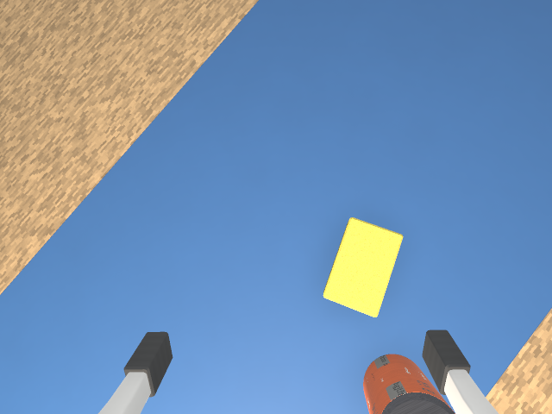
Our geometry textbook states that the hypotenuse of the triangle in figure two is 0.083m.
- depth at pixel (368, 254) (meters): 0.342
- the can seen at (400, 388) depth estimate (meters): 0.264
